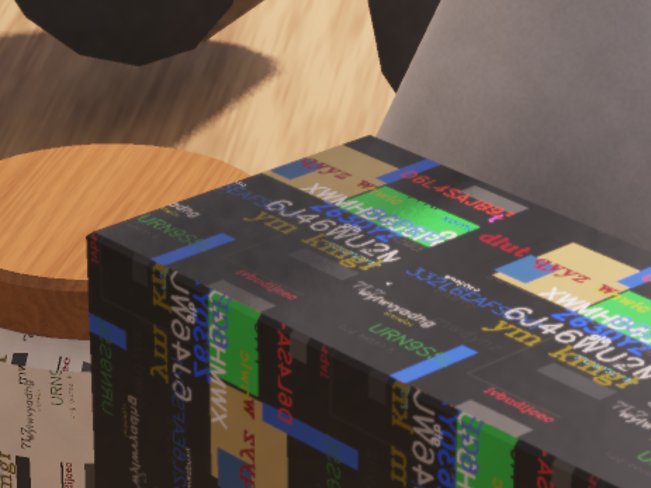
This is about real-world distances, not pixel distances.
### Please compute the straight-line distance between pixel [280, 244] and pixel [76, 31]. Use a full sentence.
The direct distance between pixel [280, 244] and pixel [76, 31] works out to 58.8 centimetres.

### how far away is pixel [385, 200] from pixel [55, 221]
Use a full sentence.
The Euclidean distance from pixel [55, 221] to pixel [385, 200] measures 26.2 centimetres.

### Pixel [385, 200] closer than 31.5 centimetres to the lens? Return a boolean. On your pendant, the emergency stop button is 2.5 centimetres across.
False.

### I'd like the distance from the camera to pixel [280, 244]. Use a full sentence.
The z-distance from the camera to pixel [280, 244] is 46.8 centimetres.

